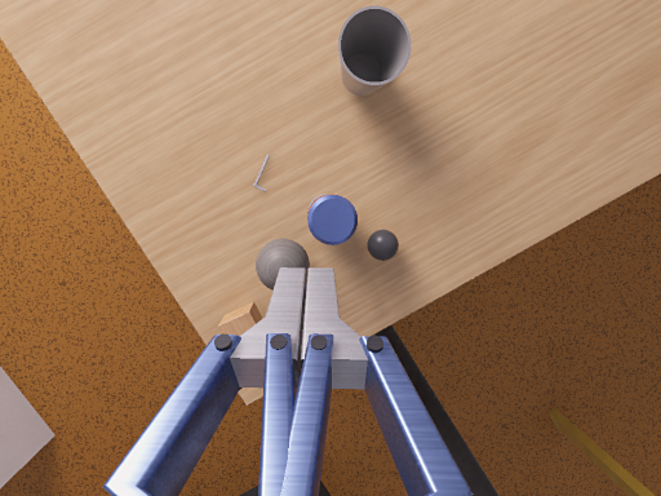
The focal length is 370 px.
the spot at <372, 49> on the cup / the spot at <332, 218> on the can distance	24 centimeters
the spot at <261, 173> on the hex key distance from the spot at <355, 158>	13 centimeters
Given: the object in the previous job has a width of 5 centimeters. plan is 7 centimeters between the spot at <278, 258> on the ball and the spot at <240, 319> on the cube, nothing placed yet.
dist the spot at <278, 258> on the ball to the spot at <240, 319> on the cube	10 centimeters
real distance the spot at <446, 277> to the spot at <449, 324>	106 centimeters
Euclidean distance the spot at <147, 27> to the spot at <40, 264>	129 centimeters
